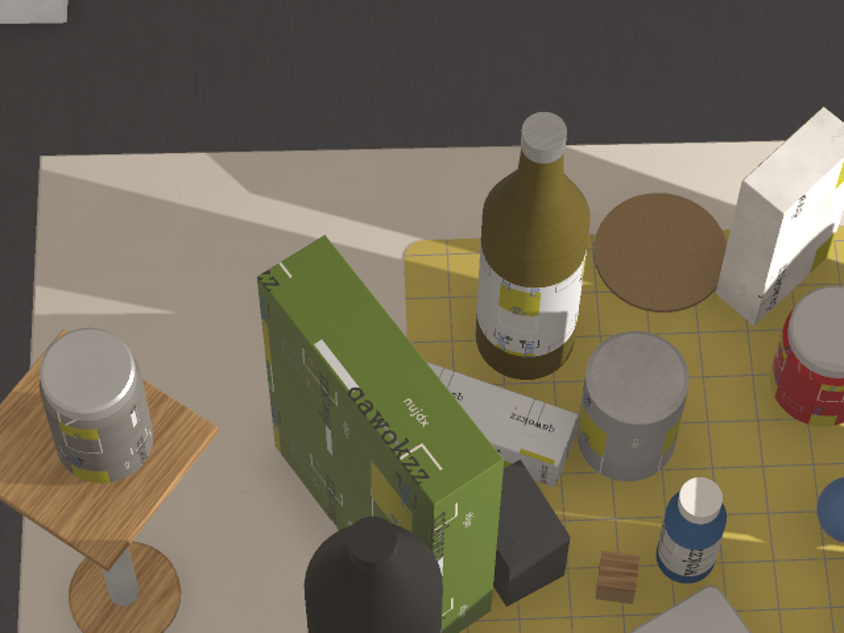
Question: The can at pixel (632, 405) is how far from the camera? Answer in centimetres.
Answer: About 182 cm

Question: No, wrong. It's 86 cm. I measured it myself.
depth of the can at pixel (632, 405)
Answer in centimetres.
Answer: 86 cm

